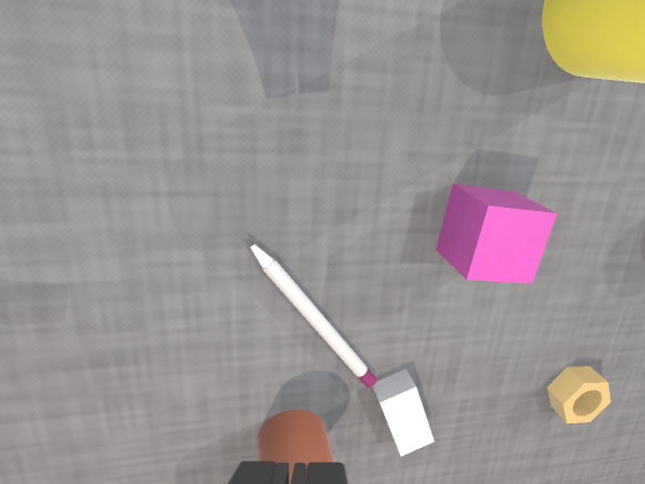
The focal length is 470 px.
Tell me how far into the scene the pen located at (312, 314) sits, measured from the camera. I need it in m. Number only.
0.233
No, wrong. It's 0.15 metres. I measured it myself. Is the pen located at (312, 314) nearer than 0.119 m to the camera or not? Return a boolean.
False
